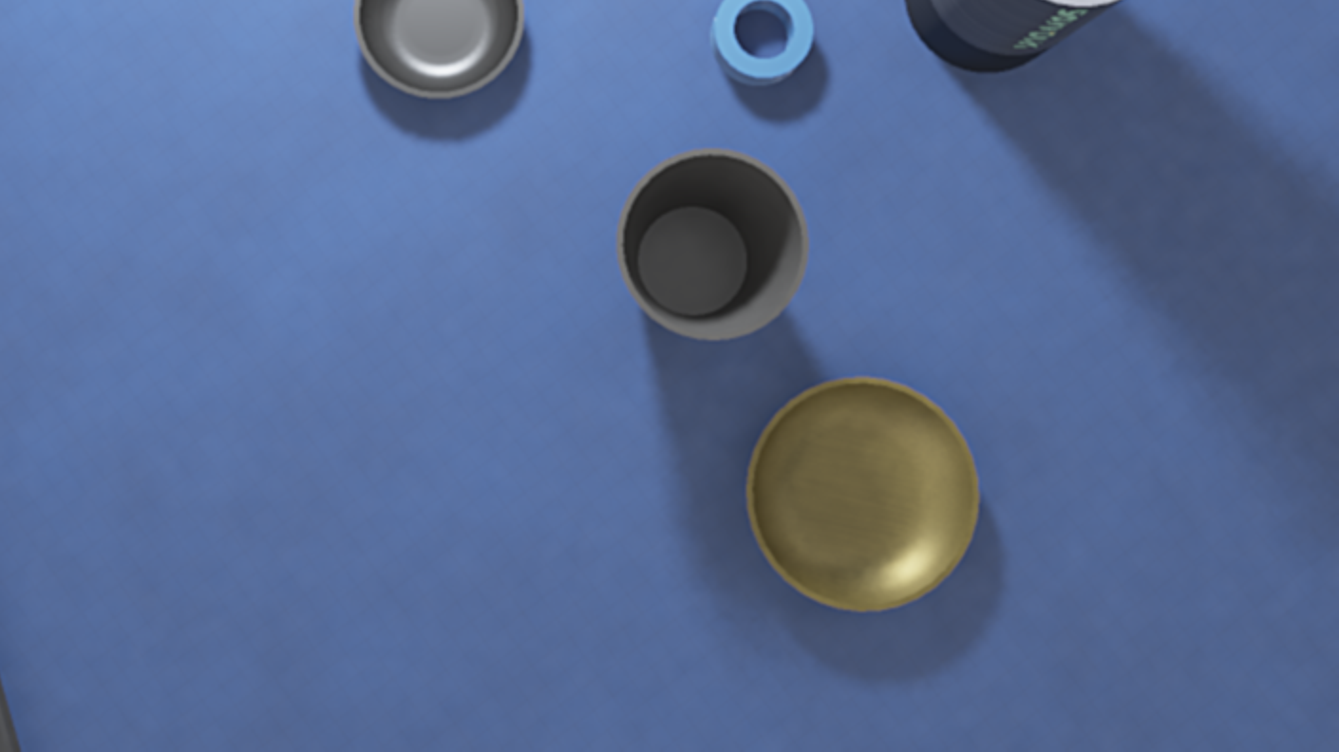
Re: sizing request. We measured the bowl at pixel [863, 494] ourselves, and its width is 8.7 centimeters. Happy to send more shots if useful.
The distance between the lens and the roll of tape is 54 centimeters.
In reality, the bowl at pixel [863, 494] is 8.7 centimeters wide.
